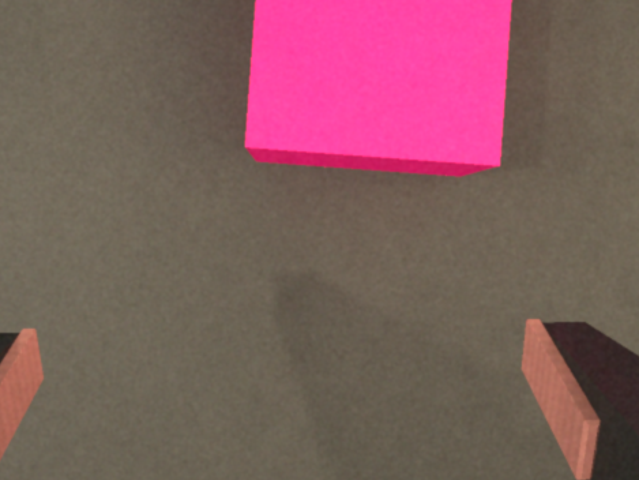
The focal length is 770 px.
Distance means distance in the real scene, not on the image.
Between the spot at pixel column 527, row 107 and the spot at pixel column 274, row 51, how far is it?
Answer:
0.082 metres
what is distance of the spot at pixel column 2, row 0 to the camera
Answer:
0.212 metres
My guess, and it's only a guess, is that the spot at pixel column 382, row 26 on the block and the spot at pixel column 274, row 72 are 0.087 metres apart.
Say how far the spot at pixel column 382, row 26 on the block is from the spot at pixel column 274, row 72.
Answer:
0.026 metres
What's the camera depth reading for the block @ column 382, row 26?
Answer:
0.172 metres
